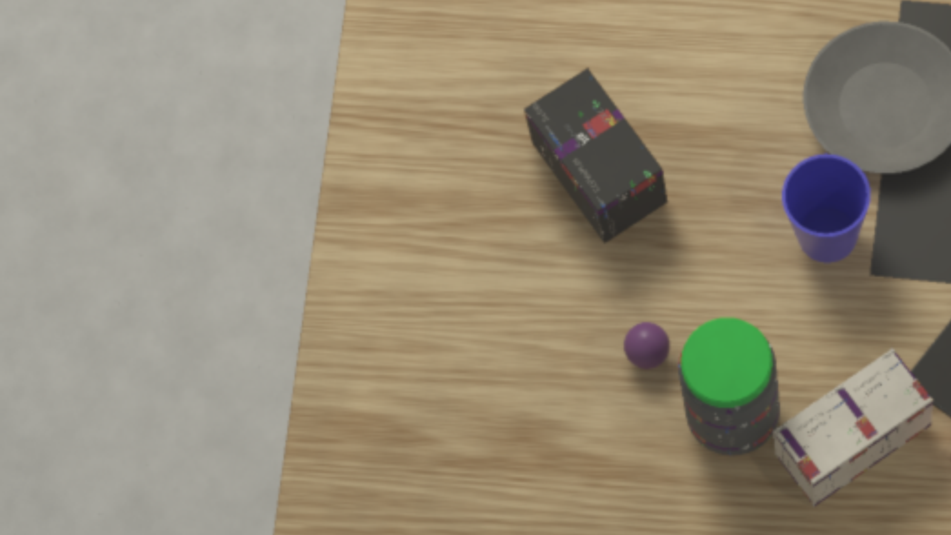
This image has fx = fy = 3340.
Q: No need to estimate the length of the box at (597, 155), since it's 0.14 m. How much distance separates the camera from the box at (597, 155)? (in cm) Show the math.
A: Physical size ~ 14.0 cm (given)
Endpoints: (550, 91), (641, 216)
Size in the image = sqrt((641 - 550)**2 + (216 - 91)**2) = 155 px
Depth = focal length * physical size / size in the image = 3340 * 14.0 / 155 = 301.7 cm
